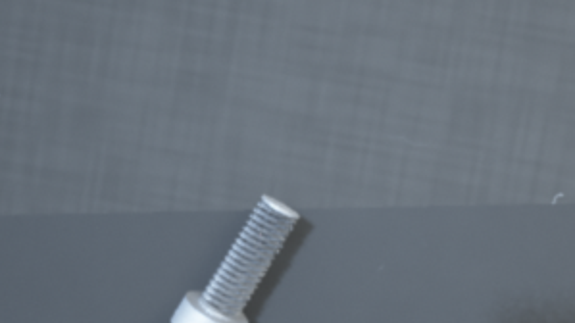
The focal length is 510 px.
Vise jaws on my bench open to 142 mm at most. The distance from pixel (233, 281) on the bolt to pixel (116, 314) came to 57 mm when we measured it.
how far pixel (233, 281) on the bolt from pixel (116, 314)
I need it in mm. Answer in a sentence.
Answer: I get 57 mm.
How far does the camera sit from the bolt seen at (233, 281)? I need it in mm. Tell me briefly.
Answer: 181 mm.
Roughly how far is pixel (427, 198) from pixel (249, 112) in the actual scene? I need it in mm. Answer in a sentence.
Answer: It comes to 76 mm.
